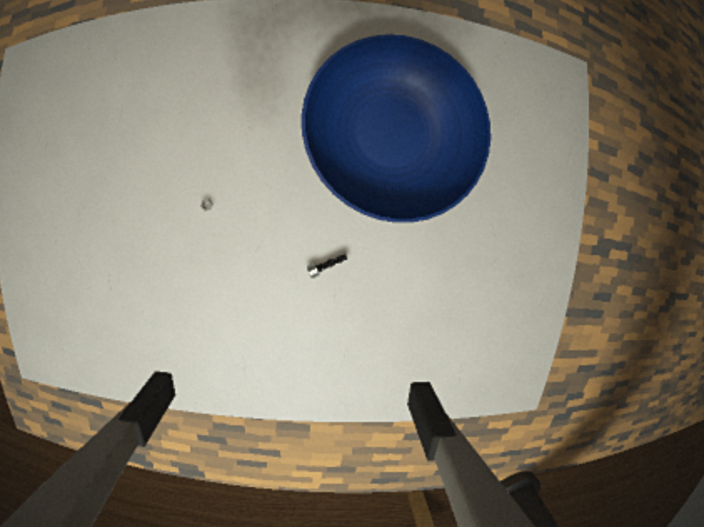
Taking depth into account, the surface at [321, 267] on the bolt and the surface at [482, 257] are 15.8 centimetres apart.
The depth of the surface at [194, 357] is 32.3 centimetres.
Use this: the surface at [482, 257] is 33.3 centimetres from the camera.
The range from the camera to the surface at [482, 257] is 33.3 centimetres.
